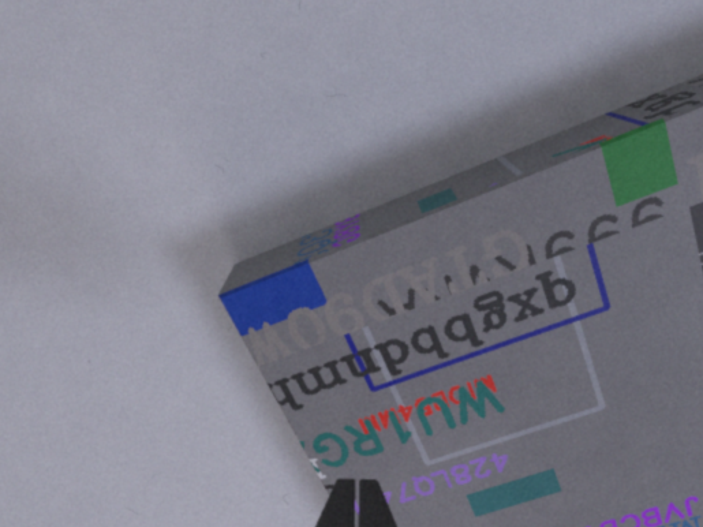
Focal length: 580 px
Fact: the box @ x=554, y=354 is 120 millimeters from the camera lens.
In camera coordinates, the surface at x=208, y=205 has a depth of 129 millimeters.
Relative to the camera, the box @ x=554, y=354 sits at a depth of 120 millimeters.
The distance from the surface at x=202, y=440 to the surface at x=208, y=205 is 64 millimeters.
